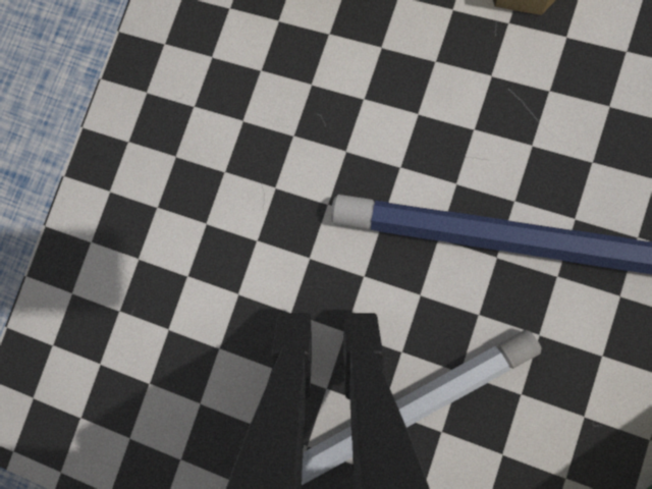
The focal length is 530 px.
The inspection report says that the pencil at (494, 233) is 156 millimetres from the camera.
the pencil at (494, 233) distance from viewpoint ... 156 millimetres.
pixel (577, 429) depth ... 155 millimetres.
